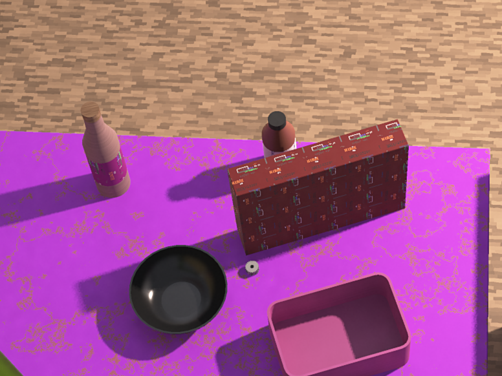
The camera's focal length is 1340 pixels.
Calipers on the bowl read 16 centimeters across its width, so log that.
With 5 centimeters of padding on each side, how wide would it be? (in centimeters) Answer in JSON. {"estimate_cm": 26}
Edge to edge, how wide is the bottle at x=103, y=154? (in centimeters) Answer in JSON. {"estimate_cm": 6}
